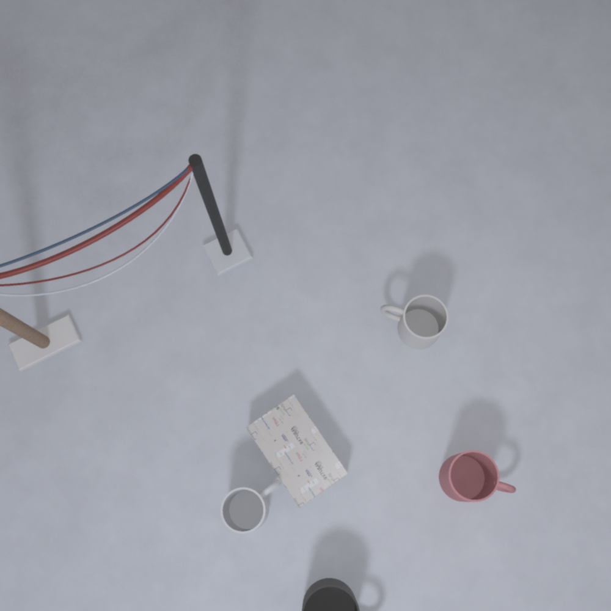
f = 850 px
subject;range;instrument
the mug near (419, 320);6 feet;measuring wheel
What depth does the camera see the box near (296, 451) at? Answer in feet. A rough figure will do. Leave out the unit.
6
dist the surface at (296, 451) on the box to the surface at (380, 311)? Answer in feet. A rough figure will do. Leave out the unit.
1
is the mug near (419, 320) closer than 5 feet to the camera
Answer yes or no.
no
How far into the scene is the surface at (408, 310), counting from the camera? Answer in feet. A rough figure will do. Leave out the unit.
6
